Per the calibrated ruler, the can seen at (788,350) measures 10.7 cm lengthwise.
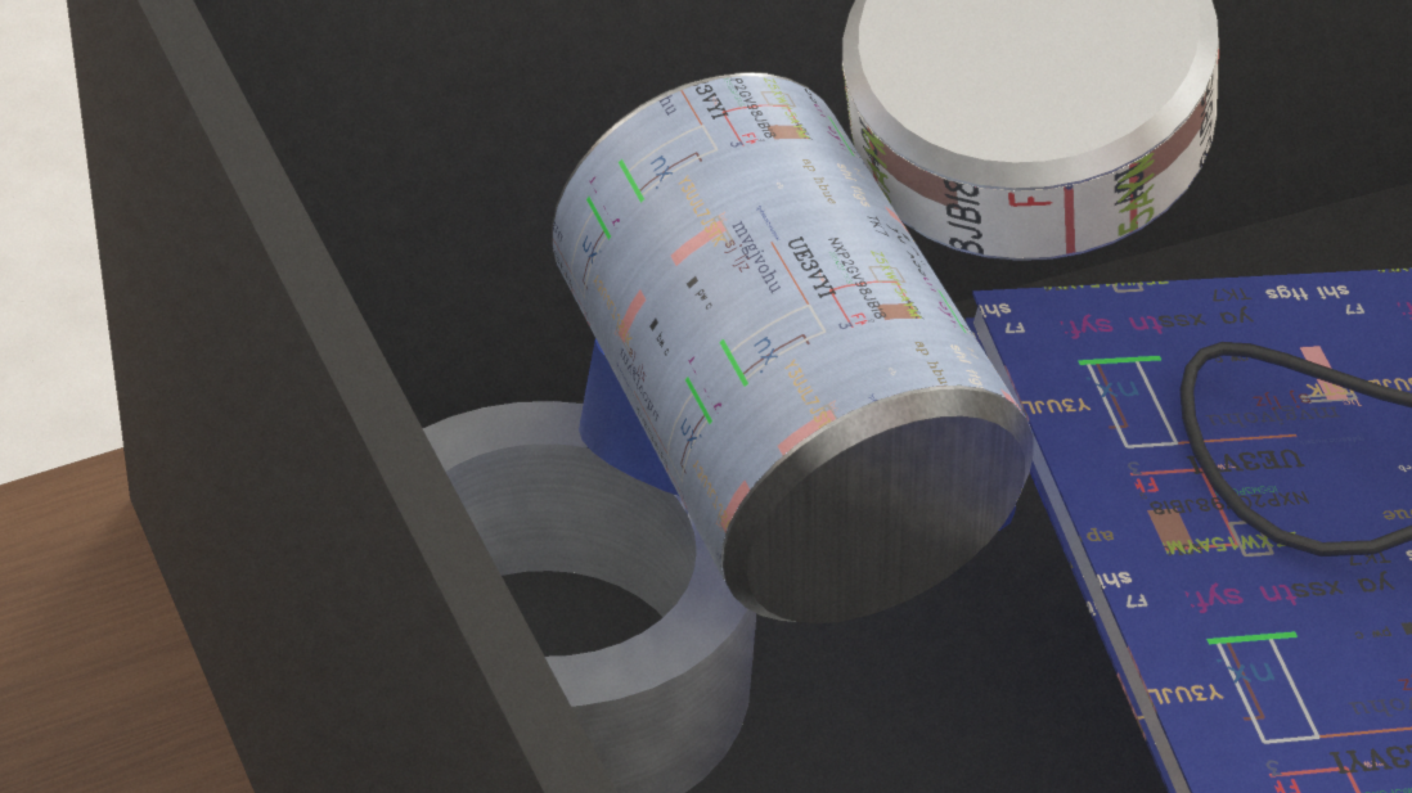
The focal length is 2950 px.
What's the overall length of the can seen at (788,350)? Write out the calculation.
True span = 10.7 cm, as given
So the length is 10.7 cm.
